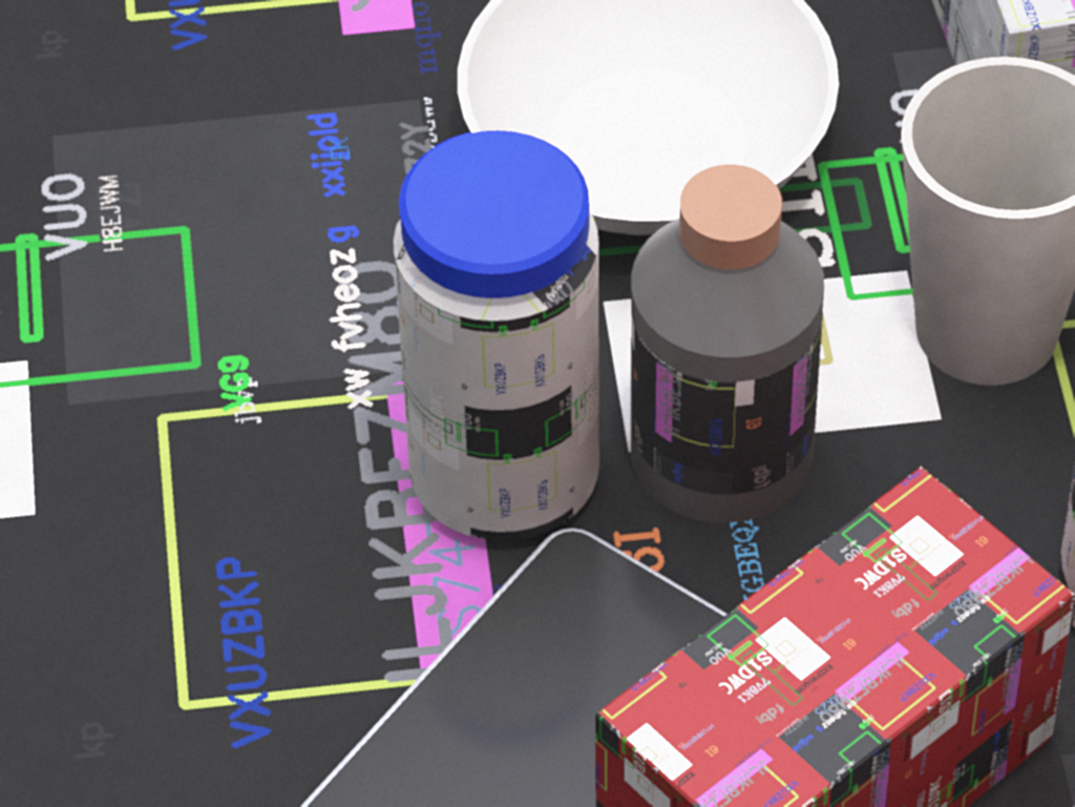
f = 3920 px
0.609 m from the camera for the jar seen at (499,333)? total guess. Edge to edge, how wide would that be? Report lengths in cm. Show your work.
Depth: about 116.4 cm
Endpoints: (400, 335), (597, 334)
Apparent span = sqrt((597 - 400)^2 + (335 - 334)^2) = 197 px
Real span = depth * apparent span / focal length = 116.4 * 197 / 3920 = 5.8 cm
